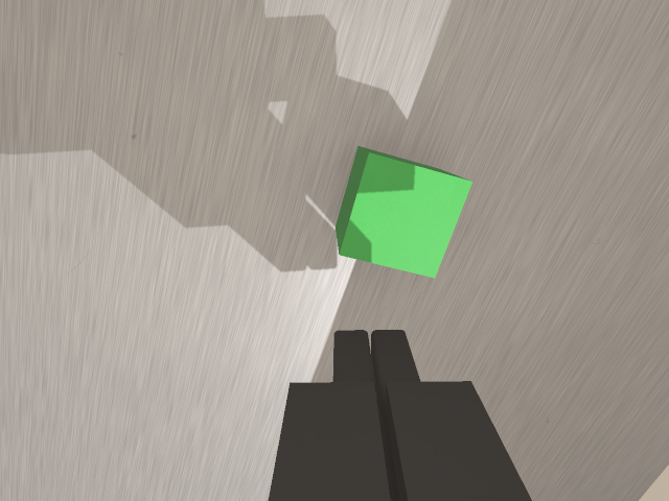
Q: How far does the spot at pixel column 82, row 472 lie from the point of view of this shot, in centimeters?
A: ~18.4cm
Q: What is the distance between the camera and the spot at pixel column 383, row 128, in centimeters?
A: ~13.3cm
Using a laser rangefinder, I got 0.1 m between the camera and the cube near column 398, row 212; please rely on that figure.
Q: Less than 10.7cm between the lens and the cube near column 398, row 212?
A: Yes
